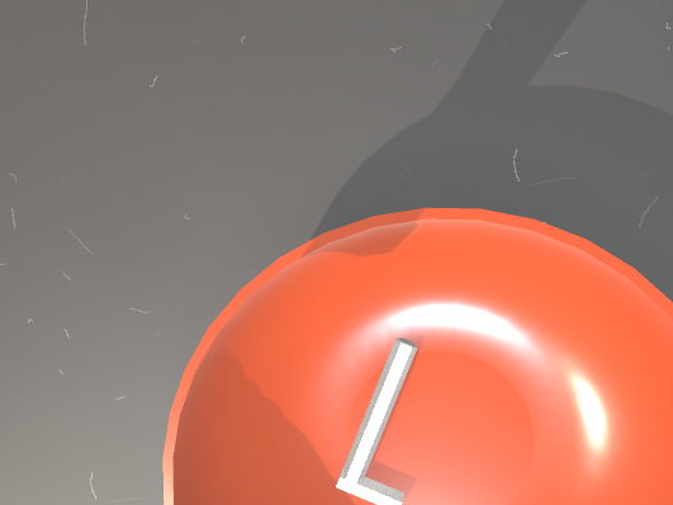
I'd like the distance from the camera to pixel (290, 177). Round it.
It's 21 centimeters away.
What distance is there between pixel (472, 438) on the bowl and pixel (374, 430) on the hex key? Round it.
Close to 3 centimeters.
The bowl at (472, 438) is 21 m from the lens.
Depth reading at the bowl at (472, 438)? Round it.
21 m can't be right. It looks like about 21 centimeters.
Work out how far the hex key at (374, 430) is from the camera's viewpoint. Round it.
That's 20 centimeters.
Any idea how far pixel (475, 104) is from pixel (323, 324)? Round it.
~9 centimeters
